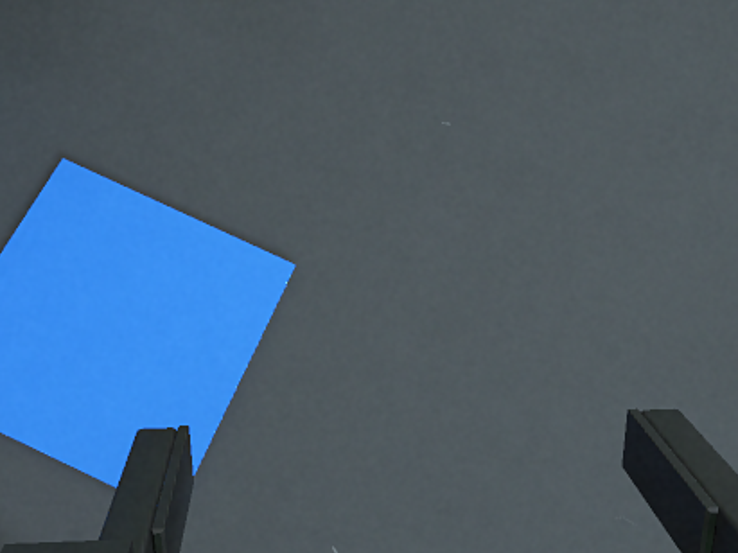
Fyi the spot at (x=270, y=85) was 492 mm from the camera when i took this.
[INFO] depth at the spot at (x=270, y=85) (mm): 492
